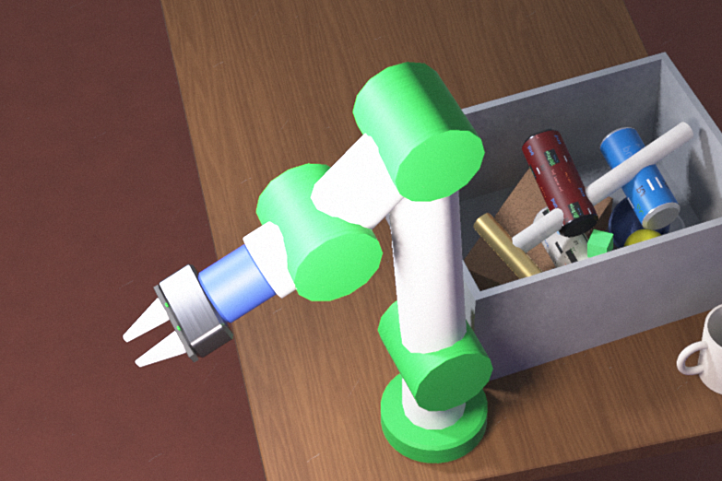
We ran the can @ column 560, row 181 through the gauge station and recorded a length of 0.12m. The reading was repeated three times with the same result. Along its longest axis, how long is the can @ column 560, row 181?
0.12m
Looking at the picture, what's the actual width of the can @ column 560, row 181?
0.04m
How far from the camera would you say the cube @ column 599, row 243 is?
2.05m
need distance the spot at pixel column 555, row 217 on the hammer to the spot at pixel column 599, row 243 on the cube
0.05m
